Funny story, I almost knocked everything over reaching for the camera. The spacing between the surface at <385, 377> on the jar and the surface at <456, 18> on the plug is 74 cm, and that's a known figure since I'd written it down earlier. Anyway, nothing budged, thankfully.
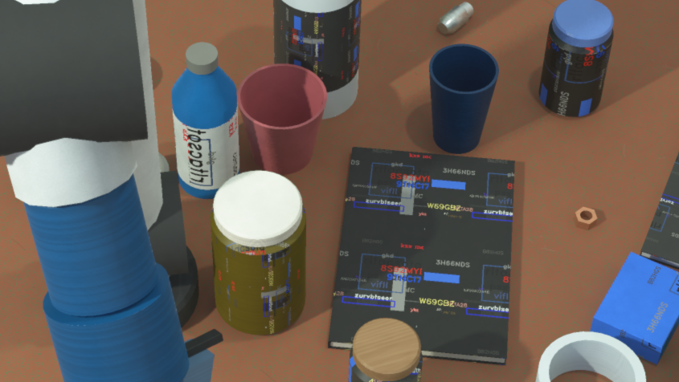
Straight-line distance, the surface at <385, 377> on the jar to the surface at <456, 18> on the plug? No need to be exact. Straight line: 74 cm.
